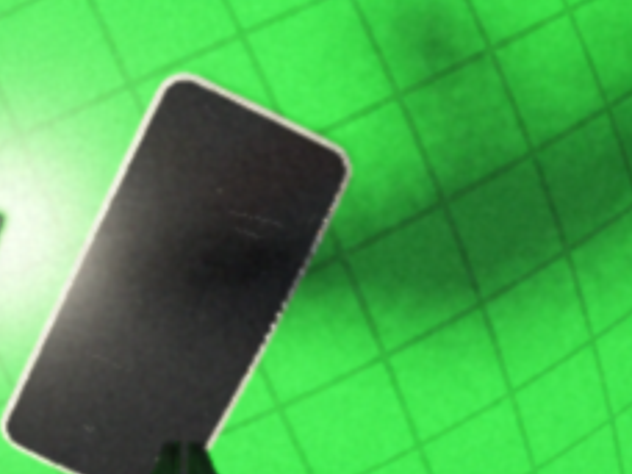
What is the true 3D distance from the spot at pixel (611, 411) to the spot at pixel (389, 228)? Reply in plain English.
The distance is about 14.3cm.
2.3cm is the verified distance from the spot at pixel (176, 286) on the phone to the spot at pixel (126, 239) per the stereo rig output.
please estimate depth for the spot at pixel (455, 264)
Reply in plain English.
The depth is 24.3cm.
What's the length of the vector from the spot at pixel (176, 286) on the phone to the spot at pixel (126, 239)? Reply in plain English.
2.3cm
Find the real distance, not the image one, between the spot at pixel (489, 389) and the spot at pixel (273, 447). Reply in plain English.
I get 8.8cm.
